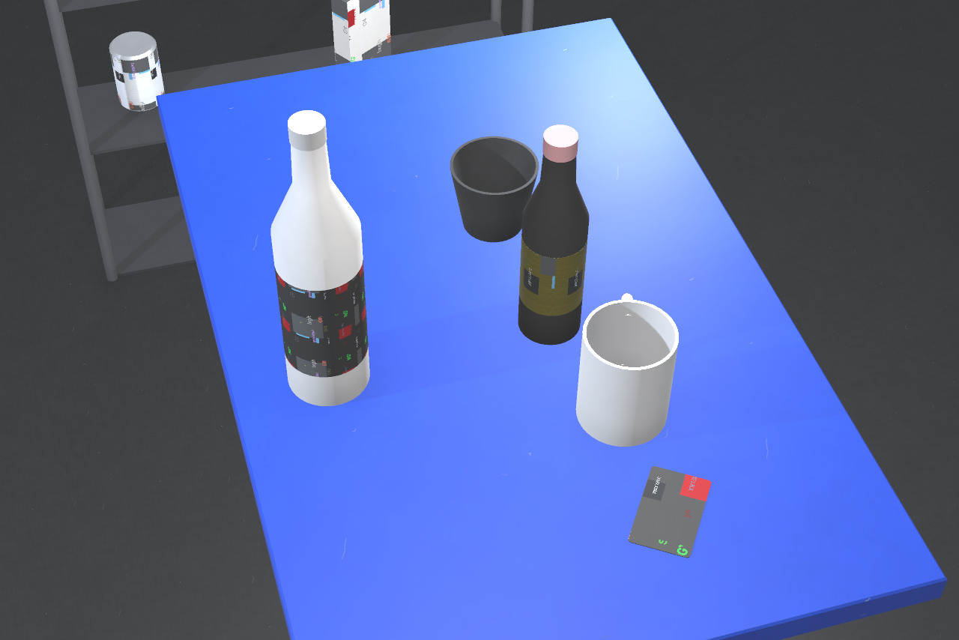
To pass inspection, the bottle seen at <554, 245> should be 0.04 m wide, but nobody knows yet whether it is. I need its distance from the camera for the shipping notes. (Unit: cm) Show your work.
Real size ≈ 5.9 cm
Endpoints: (521, 233), (587, 236)
Size in pixels = √((587 − 521)² + (236 − 233)²) = 66 px
Focal length ≈ 1570 px
Distance from the camera = focal length × real size / size in pixels = 1570 × 5.9 / 66 = 140.3 cm
